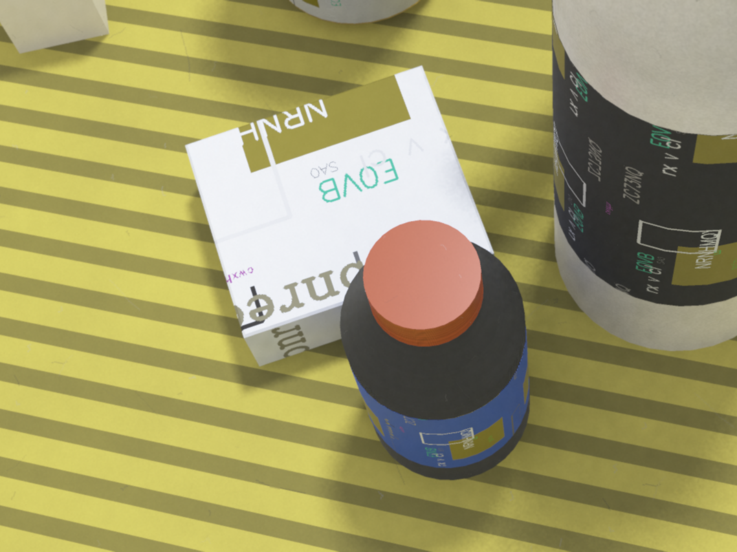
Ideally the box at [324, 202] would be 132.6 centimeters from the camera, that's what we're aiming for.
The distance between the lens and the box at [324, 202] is 50.1 centimeters.
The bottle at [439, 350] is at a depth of 41 centimeters.
